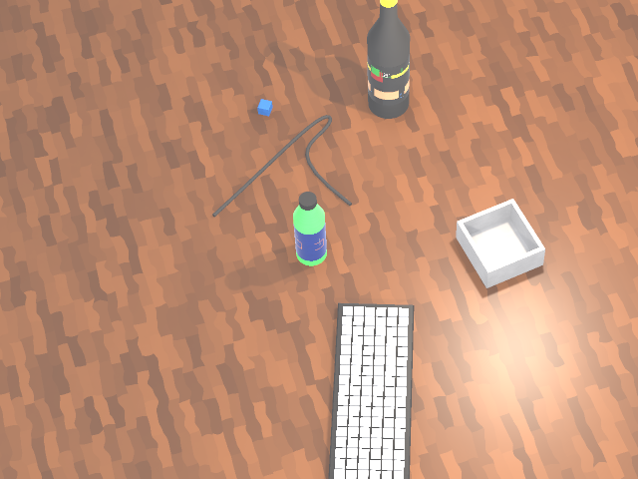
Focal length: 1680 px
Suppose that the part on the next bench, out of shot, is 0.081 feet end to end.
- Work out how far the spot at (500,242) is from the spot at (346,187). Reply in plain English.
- The distance is about 1 foot.
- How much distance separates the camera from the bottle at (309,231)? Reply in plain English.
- It's 9.3 feet away.
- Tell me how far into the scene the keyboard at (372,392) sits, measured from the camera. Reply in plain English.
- Roughly 9.1 feet from the viewpoint.
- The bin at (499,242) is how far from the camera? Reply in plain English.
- About 9.6 feet.
